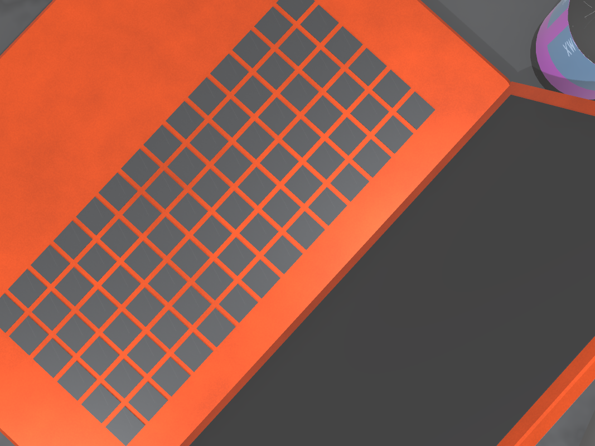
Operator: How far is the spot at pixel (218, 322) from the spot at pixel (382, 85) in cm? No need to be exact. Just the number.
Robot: 17
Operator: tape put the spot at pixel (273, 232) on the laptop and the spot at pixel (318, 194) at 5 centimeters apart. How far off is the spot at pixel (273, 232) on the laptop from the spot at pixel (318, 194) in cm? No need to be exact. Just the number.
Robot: 5
